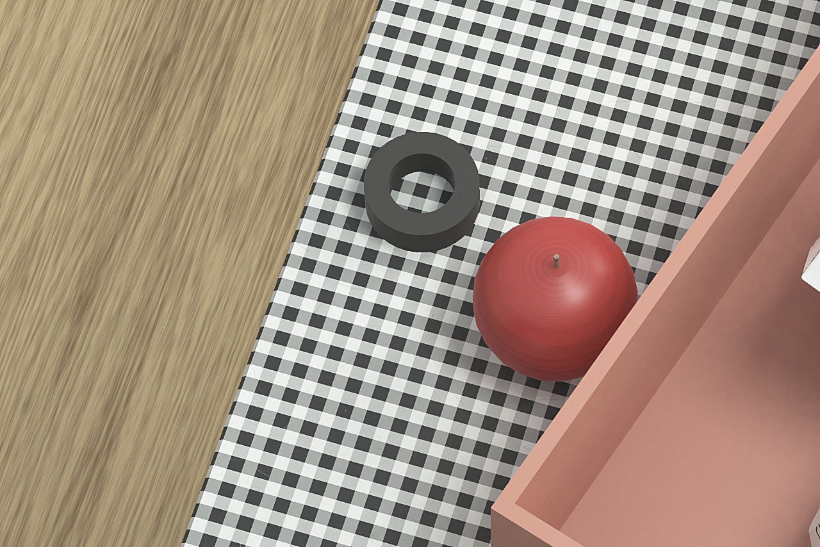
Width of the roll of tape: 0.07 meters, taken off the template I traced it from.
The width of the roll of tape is 0.07 meters.
